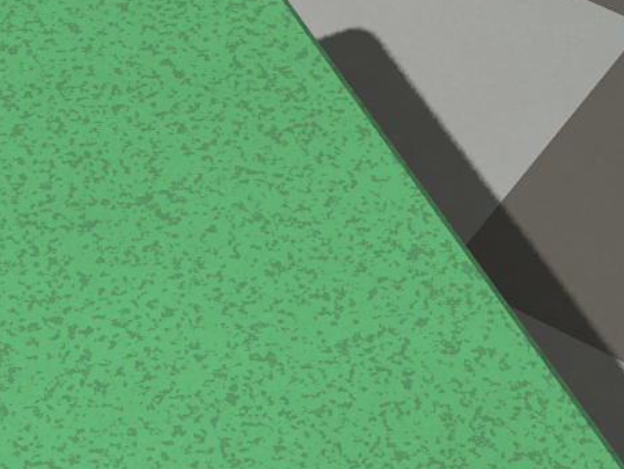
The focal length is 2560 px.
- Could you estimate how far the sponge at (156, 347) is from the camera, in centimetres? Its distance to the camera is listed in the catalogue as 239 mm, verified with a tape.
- The depth at the sponge at (156, 347) is 23.9 cm.
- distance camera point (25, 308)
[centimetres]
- In camera coordinates, point (25, 308) has a depth of 24.2 cm.
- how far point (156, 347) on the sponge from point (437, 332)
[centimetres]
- The distance from point (156, 347) on the sponge to point (437, 332) is 2.6 cm.
